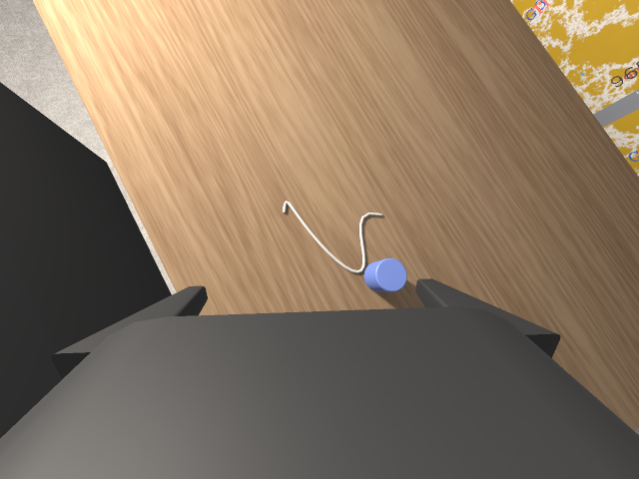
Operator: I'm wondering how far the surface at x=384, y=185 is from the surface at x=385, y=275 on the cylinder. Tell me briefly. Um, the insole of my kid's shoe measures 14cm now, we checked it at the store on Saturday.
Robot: Somewhere around 15.9cm.
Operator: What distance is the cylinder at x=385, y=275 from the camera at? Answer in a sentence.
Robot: It's about 31.8cm away.
